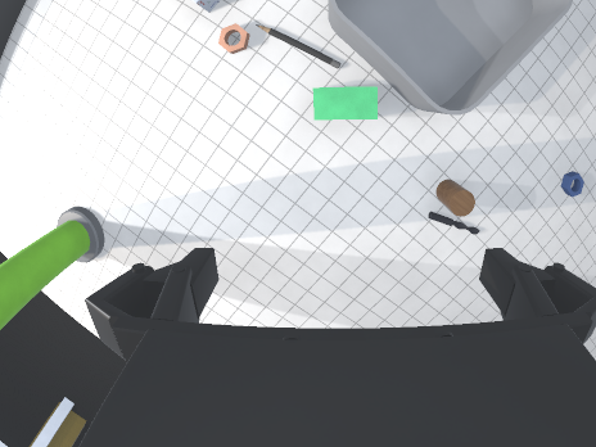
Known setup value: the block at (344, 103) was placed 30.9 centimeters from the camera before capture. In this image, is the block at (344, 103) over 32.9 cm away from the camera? Nope.
